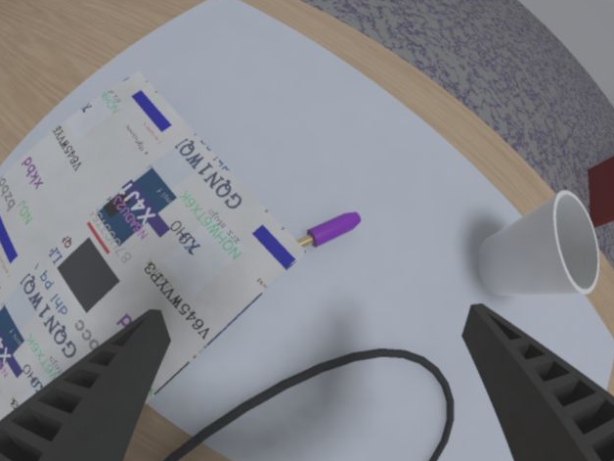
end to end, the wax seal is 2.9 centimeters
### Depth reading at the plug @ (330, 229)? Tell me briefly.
Depth: 17.7 centimeters.

